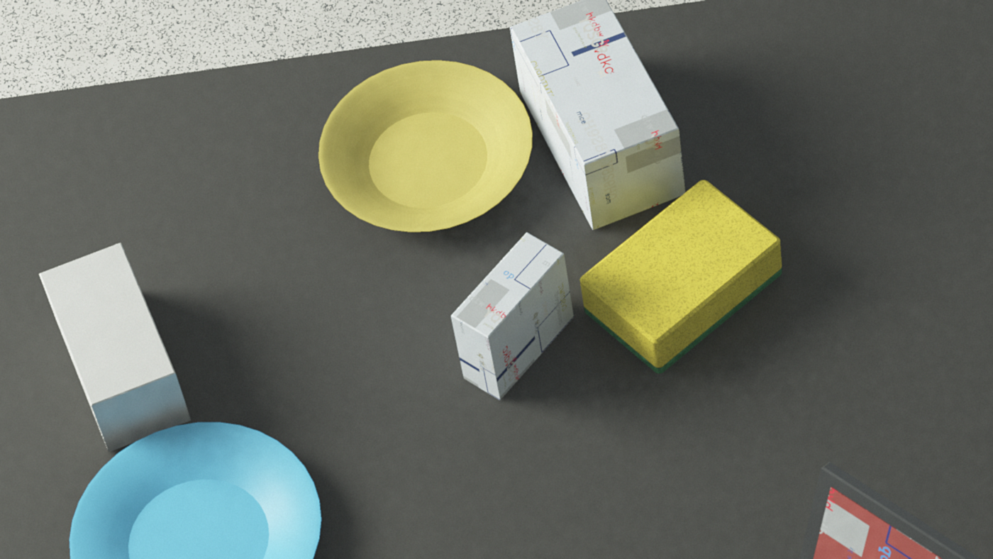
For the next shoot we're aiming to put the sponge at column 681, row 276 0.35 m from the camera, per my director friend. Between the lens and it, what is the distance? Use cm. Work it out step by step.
Real size ~ 12.1 cm
Opposite edges: (610, 334), (752, 217)
Size in the image = sqrt((752 - 610)**2 + (334 - 217)**2) = 184 px
Focal length ~ 3370 px
Depth = focal length * real size / size in the image = 3370 * 12.1 / 184 = 221.6 cm
